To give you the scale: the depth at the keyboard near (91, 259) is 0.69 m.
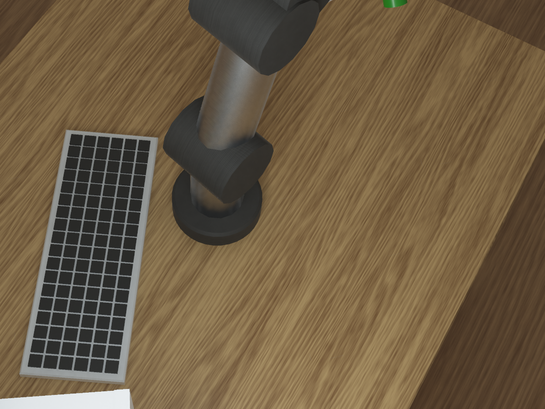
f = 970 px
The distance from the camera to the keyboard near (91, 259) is 0.69 m.
